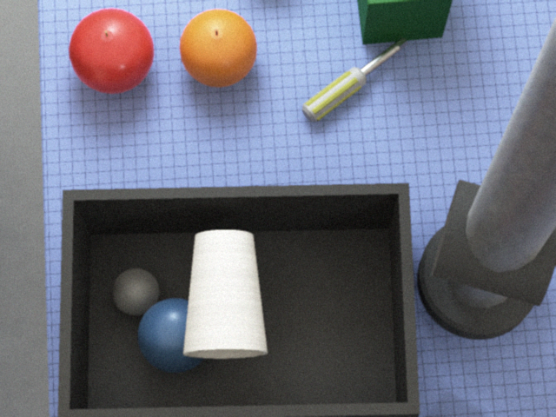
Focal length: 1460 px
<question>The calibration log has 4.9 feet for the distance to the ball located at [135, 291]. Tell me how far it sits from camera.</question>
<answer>4.9 feet</answer>
